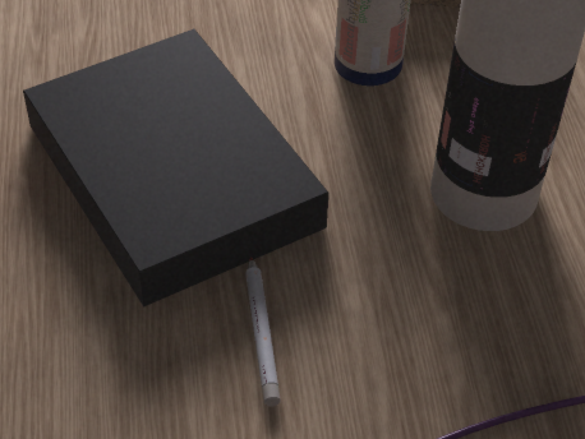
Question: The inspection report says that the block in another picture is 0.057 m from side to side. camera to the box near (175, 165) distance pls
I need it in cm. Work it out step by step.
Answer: True size ≈ 17.0 cm
Opposite edges: (85, 214), (258, 107)
Size in pixels = √((258 - 85)² + (214 - 107)²) = 203 px
Focal length ≈ 1170 px
Depth = focal length · true size / size in pixels = 1170 · 17.0 / 203 = 98.0 cm
